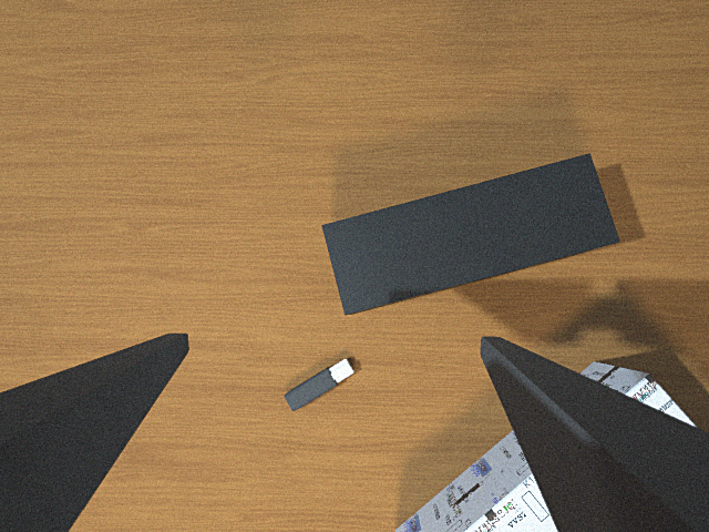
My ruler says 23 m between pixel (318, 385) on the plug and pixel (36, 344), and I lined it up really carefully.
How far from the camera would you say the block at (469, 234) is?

27.2 cm

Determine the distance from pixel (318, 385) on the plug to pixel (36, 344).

That 23 m doesn't fit this picture. I'd estimate 22.9 cm.

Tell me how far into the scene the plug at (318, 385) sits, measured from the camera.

32.6 cm

